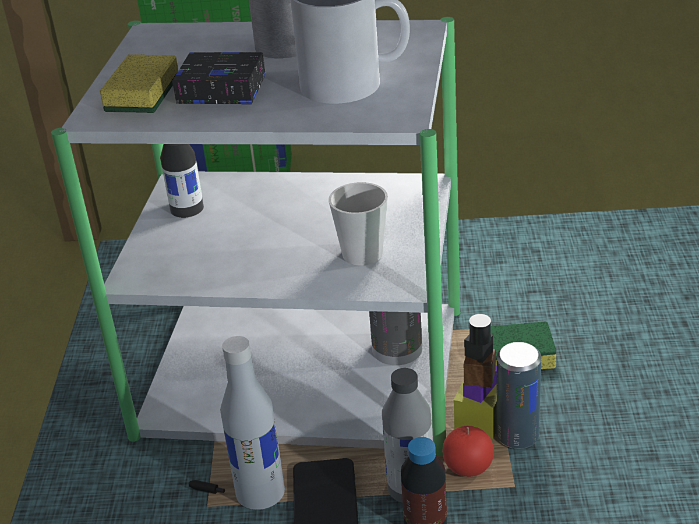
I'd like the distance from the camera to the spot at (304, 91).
Seen from the camera, the spot at (304, 91) lies at a depth of 1.26 m.

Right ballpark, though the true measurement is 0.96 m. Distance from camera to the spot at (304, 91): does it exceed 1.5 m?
No

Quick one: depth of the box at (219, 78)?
Seen from the camera, the box at (219, 78) lies at a depth of 0.95 m.

